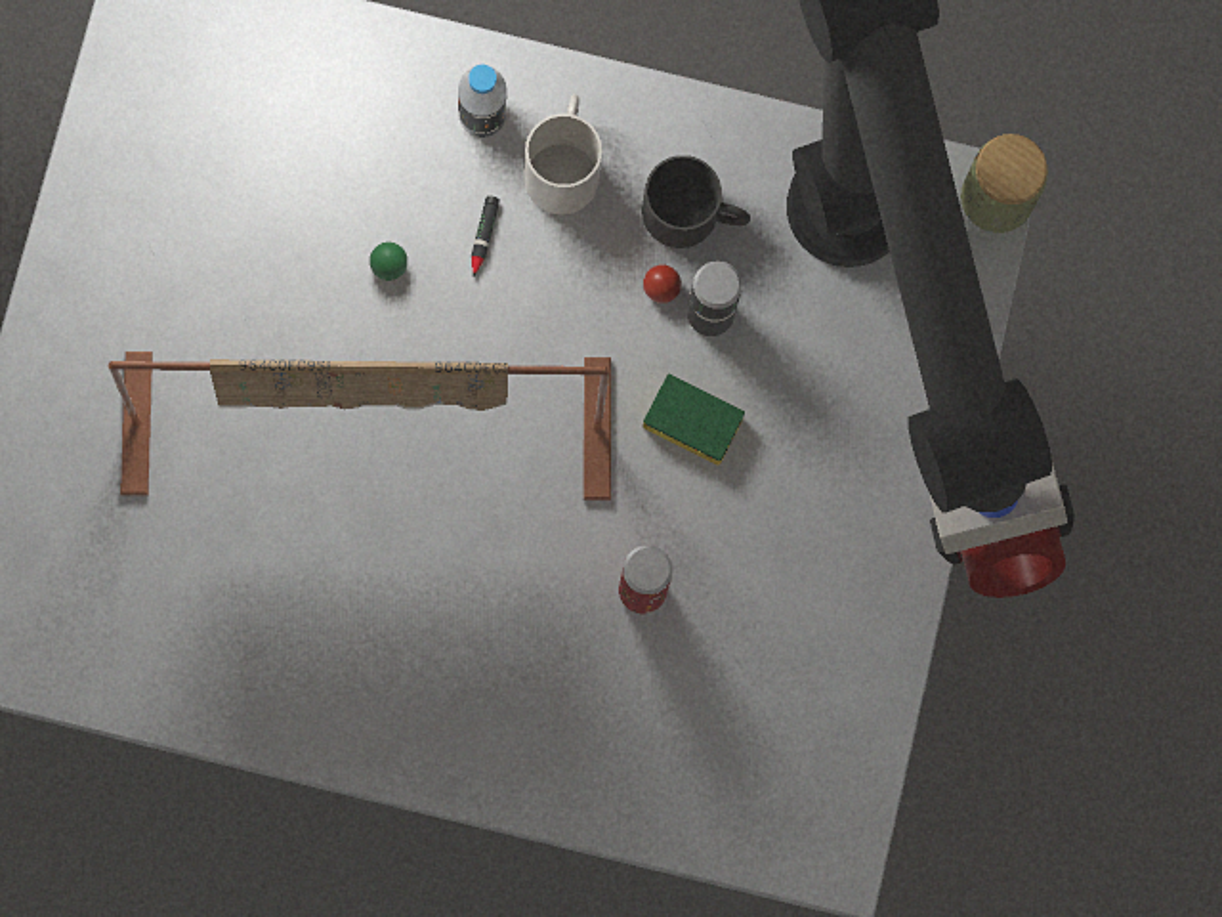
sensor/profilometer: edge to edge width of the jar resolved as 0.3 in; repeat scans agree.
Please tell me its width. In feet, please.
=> It looks closer to 0.3 ft, so I'd double-check that 0.3 in.
